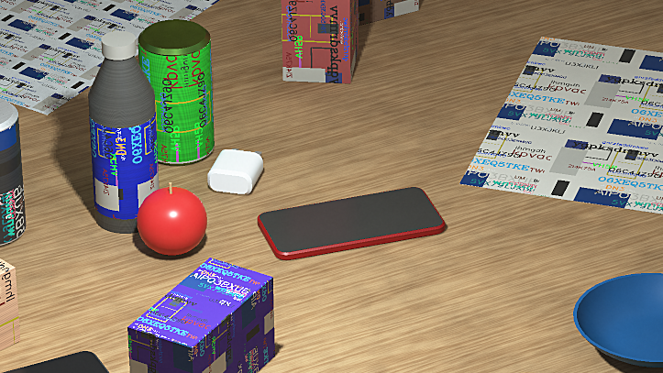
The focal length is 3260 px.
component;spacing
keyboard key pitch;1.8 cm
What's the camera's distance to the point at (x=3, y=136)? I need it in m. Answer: 2.83
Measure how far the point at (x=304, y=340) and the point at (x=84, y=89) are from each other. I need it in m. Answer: 0.49
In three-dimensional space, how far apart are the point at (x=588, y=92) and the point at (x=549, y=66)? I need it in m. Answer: 0.06
